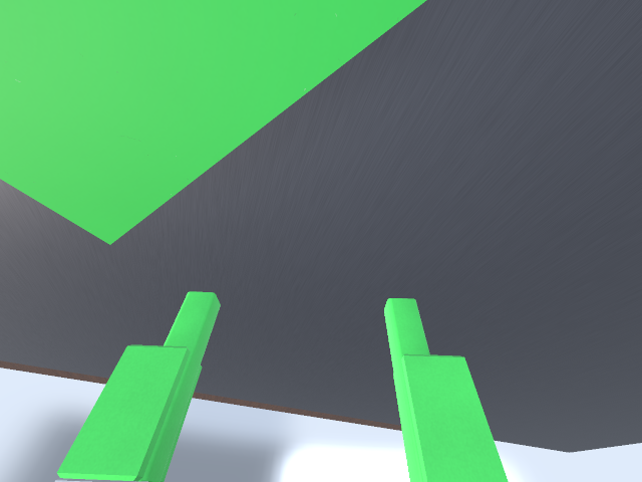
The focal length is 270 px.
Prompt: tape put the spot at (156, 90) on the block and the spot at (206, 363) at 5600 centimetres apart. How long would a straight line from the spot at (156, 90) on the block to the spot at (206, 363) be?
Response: Roughly 37.3 centimetres. The 5600 centimetres figure must have the wrong number or unit.

